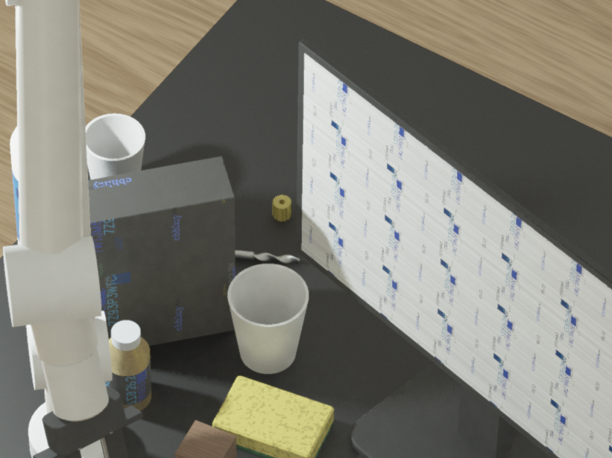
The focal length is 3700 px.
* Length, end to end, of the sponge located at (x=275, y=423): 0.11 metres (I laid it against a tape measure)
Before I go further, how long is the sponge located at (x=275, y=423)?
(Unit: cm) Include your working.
Actual size ≈ 11.0 cm, as given
There's nothing to calculate: the length is 11.0 cm.
